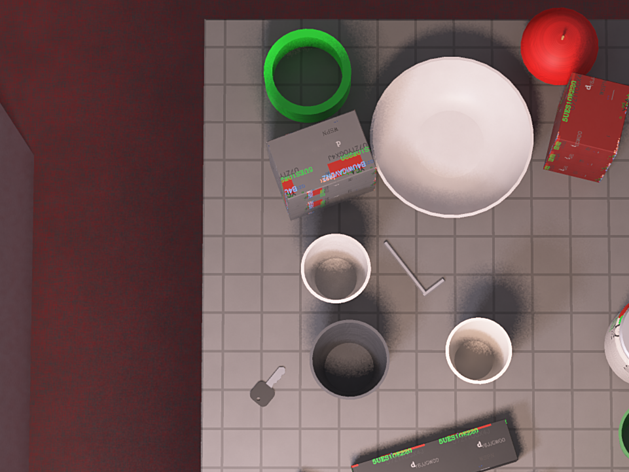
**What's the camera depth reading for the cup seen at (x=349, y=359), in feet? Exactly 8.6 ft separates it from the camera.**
8.6 ft

